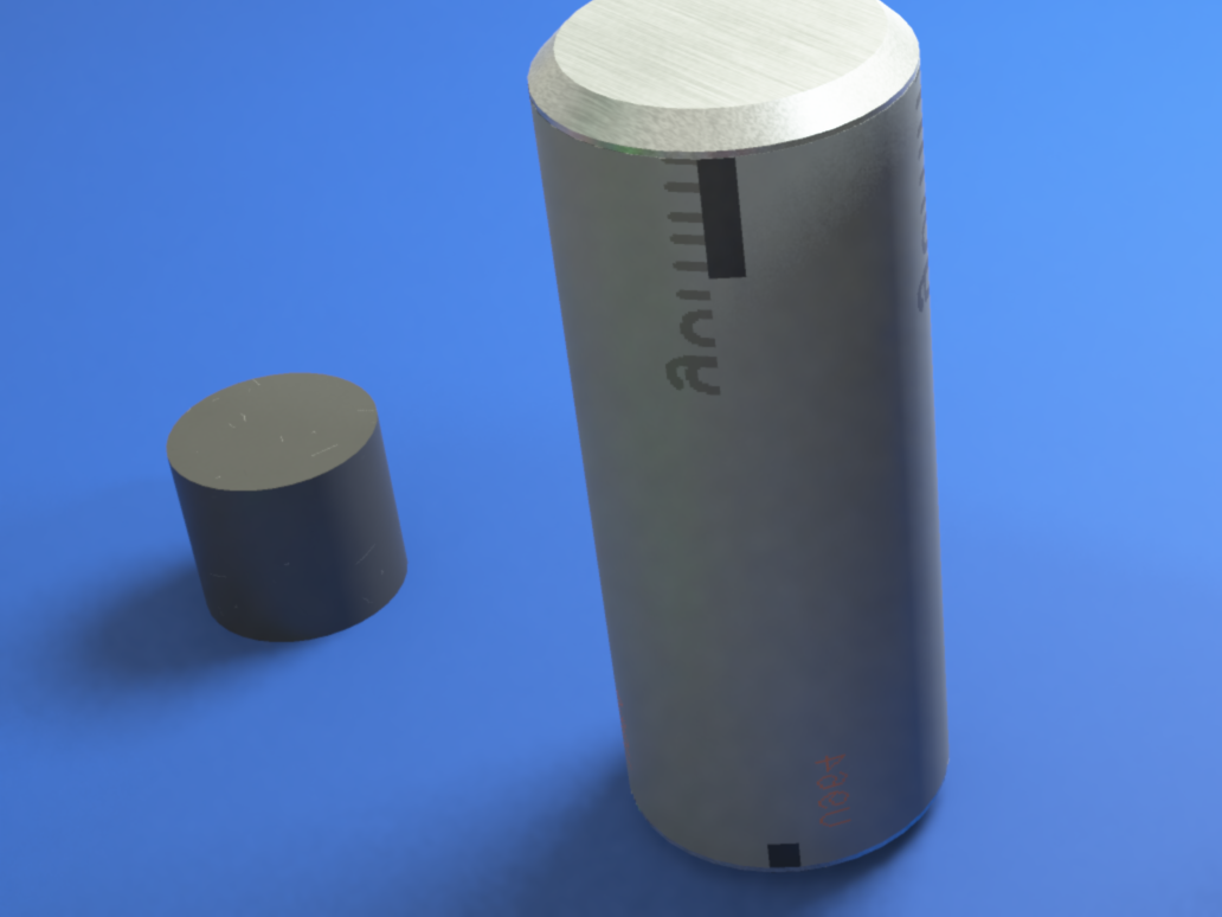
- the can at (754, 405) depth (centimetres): 32.1
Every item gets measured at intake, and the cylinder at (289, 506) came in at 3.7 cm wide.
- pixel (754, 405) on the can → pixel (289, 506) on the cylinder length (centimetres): 12.9
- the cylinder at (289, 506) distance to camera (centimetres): 41.7
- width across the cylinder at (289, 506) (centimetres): 3.7
